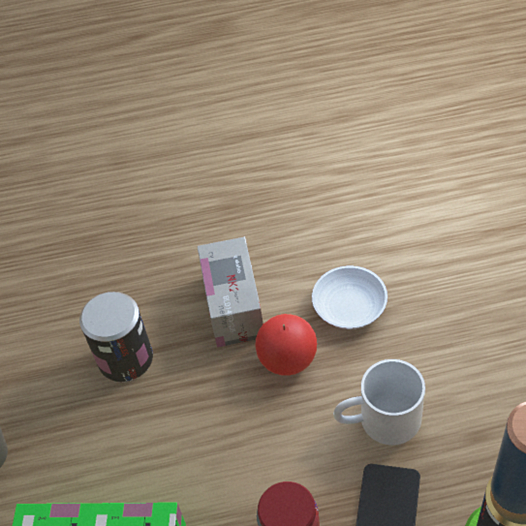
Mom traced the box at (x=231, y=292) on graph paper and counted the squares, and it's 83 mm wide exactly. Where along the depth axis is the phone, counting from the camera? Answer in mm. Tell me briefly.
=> The camera sees the phone at a depth of 1464 mm.
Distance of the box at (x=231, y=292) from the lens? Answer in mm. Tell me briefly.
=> The range from the camera to the box at (x=231, y=292) is 1621 mm.
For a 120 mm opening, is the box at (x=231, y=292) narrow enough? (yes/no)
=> Yes
